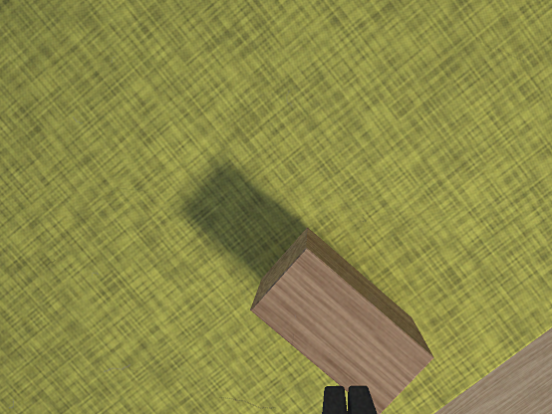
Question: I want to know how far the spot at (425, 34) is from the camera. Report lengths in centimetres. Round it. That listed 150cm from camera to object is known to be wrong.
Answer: 27cm.

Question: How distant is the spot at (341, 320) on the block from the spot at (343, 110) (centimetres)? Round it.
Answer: 10cm.

